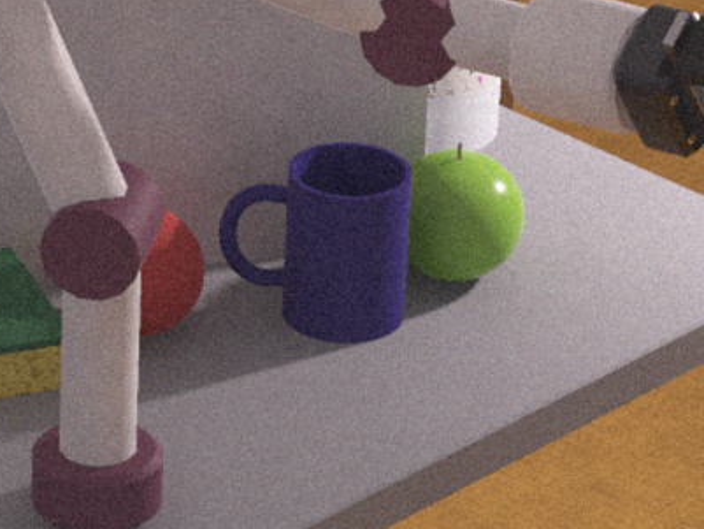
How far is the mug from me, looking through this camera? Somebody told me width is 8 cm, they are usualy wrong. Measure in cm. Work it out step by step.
Actual size ≈ 10.4 cm
Edge pixels: (219, 236), (407, 246)
Size in the image = √((407 − 219)² + (246 − 236)²) = 188 px
Focal length ≈ 5040 px
Distance from the camera = focal length × actual size / size in the image = 5040 × 10.4 / 188 = 278.8 cm
